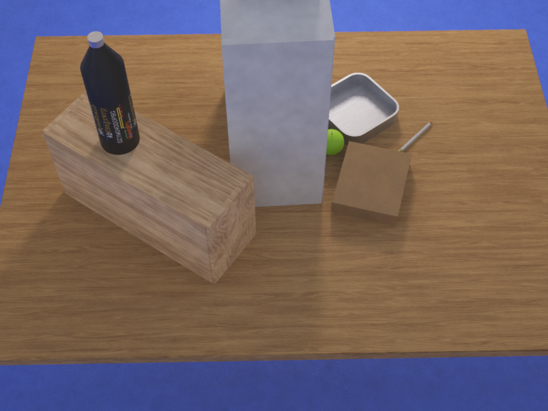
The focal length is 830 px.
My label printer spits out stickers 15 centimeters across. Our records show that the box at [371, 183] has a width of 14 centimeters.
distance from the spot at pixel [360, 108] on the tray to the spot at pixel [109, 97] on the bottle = 68 centimeters
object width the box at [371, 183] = 14 centimeters
